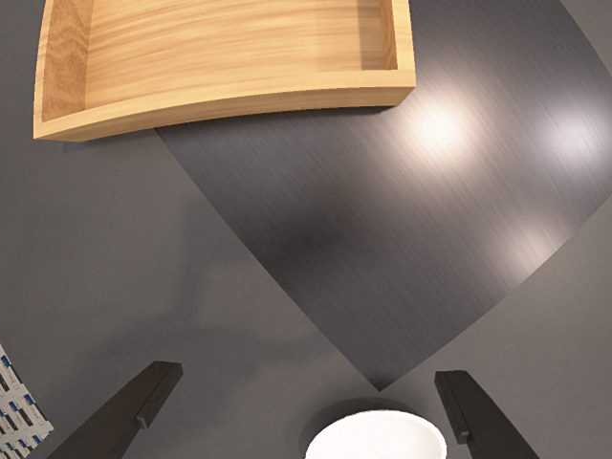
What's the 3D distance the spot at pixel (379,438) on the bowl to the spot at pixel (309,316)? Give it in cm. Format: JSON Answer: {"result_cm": 9.7}
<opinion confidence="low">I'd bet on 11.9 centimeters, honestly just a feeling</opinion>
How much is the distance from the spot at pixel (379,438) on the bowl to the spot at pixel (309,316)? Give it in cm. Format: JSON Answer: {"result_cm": 9.7}
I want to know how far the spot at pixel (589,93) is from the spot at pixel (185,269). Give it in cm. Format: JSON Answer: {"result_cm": 26.4}
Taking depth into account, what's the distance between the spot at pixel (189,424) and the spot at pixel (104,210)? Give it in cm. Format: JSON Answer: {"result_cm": 15.2}
